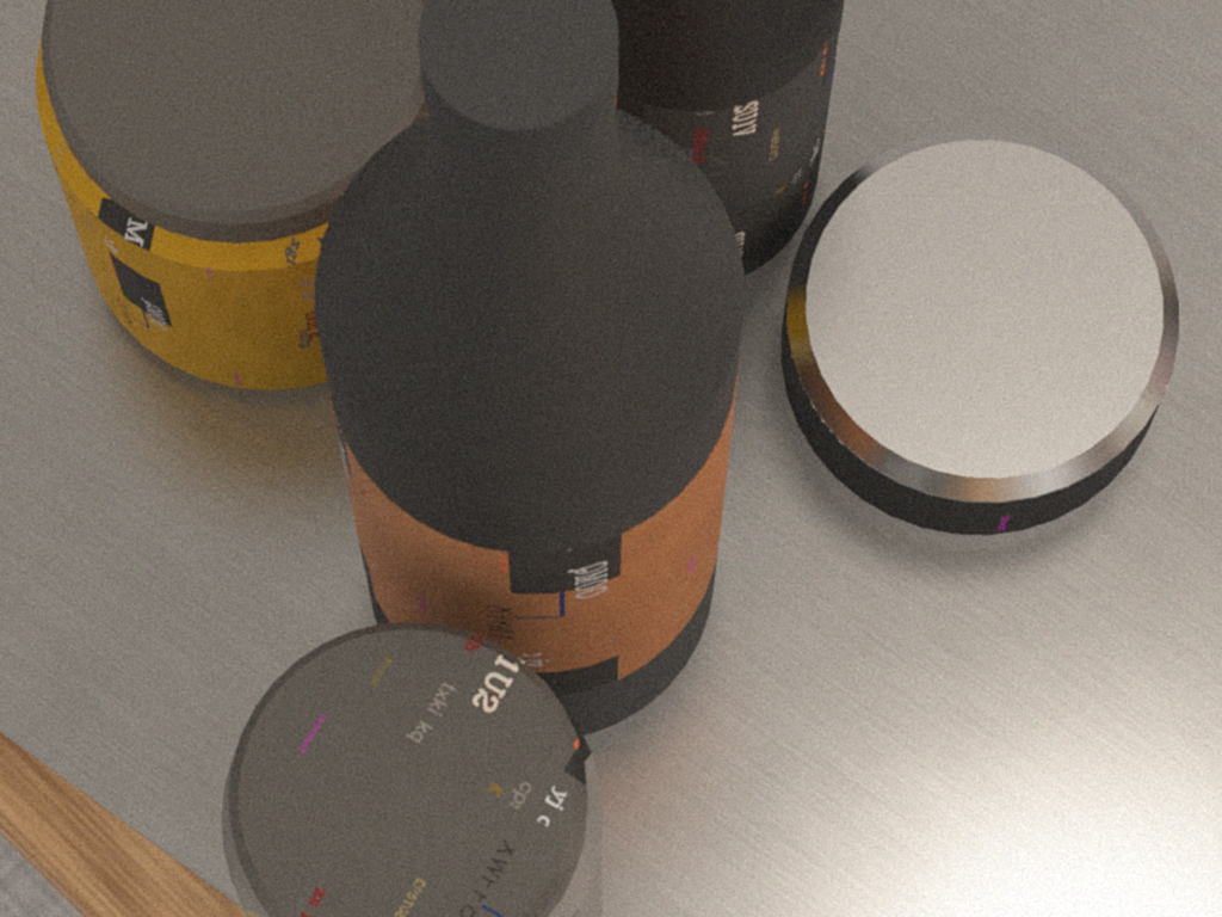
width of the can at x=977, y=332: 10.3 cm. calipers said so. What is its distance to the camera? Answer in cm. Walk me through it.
Physical size ~ 10.3 cm, as given
Edges: (792, 263), (1160, 401)
Size in the image = sqrt((1160 - 792)**2 + (401 - 263)**2) = 393 px
Focal length ~ 4110 px
Depth = focal length * physical size / size in the image = 4110 * 10.3 / 393 = 107.7 cm
